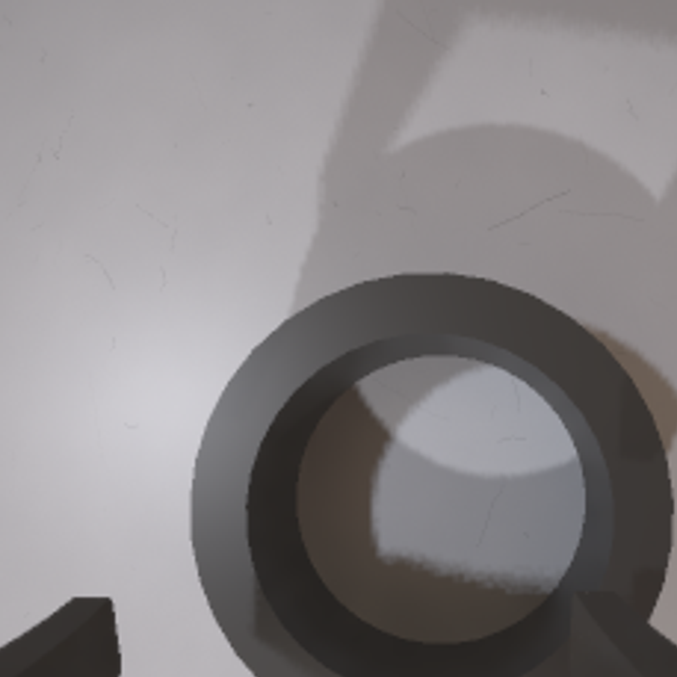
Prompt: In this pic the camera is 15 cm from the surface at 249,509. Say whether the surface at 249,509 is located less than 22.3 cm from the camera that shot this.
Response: Yes

